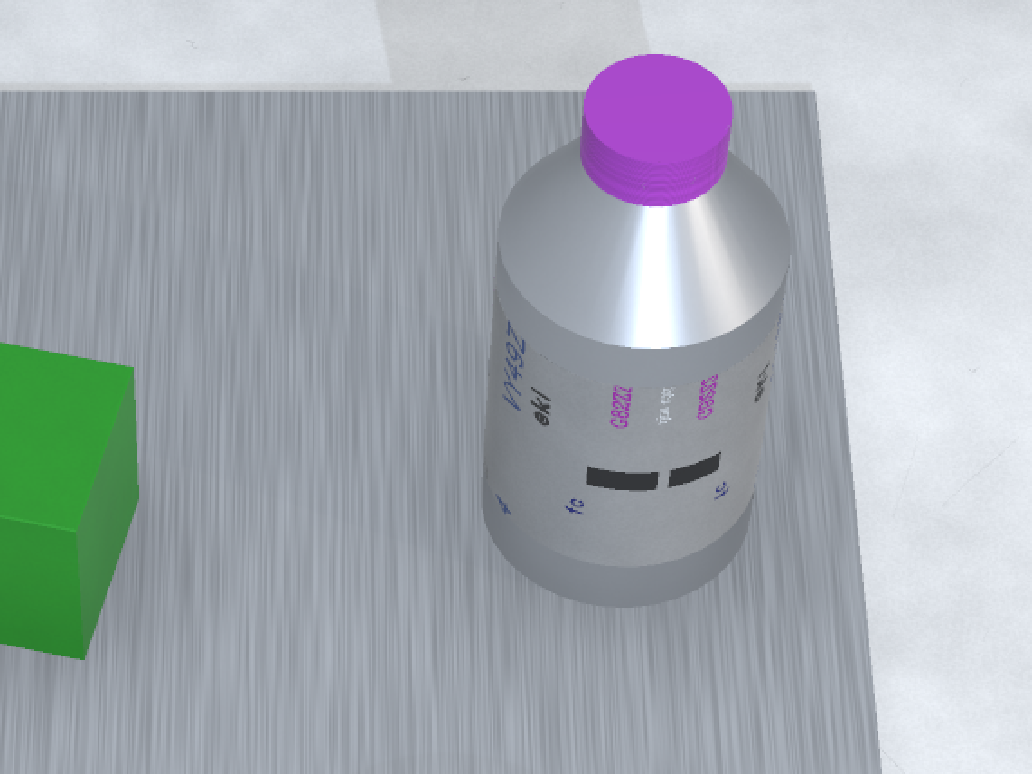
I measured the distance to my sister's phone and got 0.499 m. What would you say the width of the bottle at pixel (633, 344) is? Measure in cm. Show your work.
Depth ~ 85.7 cm
Opposite edges: (494, 310), (775, 350)
Span in the image = sqrt((775 - 494)**2 + (350 - 310)**2) = 284 px
Focal length ~ 4090 px
True span = depth * span in the image / focal length = 85.7 * 284 / 4090 = 6.0 cm
